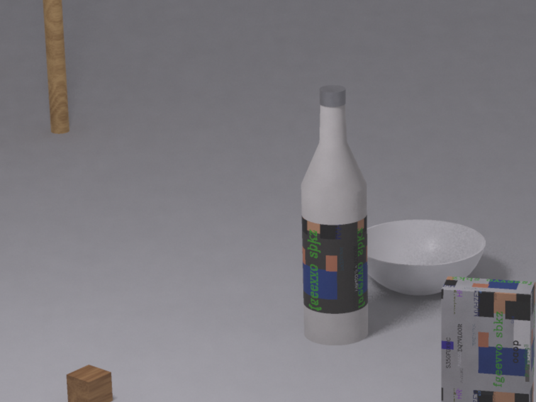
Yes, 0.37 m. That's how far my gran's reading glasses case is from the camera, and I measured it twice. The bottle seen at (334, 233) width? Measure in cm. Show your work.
Depth ≈ 262.1 cm
Edge pixels: (302, 215), (366, 214)
Apparent size = √((366 - 302)² + (215 - 214)²) = 64 px
Focal length ≈ 2270 px
Actual size = depth · apparent size / focal length = 262.1 · 64 / 2270 = 7.4 cm
